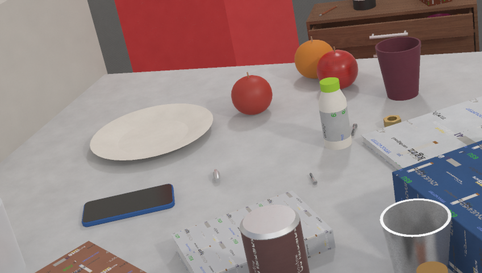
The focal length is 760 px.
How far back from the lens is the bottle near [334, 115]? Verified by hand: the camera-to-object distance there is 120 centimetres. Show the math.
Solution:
Depth ≈ 120.0 cm (as stated)
So the depth is 120.0 cm.
